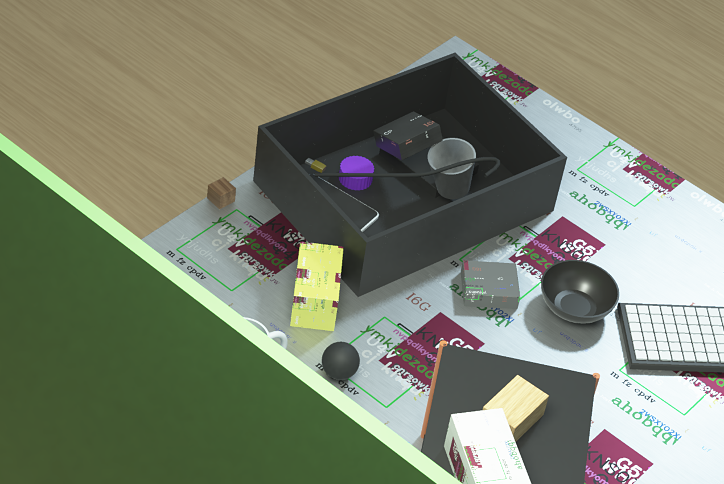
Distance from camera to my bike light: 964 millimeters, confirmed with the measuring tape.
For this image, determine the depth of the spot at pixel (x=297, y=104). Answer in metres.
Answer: 4.52 metres
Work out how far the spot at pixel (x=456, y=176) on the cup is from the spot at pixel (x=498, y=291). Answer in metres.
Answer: 0.21 metres
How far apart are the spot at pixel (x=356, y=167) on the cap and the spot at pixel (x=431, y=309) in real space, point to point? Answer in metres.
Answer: 0.31 metres
